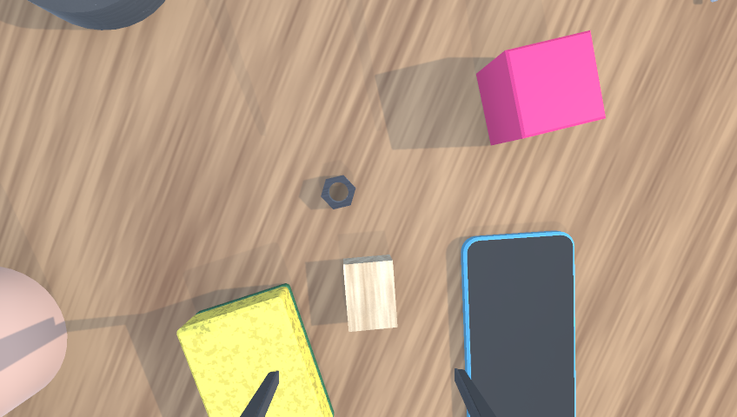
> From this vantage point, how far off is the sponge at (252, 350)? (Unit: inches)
8
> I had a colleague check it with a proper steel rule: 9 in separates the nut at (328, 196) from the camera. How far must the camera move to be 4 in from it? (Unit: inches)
5
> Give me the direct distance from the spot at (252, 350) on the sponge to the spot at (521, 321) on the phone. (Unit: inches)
7
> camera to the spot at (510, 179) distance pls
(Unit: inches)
10
